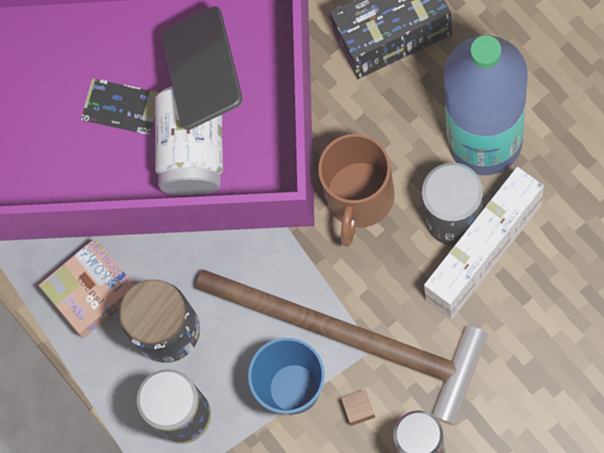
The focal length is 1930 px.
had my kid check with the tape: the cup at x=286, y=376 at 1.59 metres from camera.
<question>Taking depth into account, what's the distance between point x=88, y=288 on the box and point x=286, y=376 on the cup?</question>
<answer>0.18 metres</answer>
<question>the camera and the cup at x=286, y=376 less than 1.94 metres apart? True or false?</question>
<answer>True</answer>
